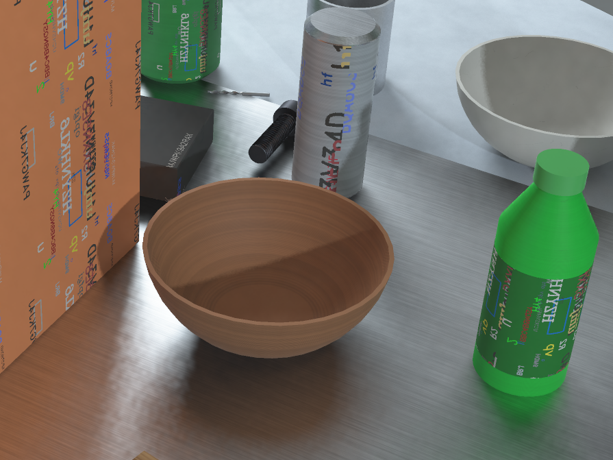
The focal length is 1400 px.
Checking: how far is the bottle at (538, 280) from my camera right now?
around 811 mm

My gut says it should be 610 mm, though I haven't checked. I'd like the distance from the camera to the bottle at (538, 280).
around 811 mm

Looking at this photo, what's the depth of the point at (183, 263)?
around 909 mm

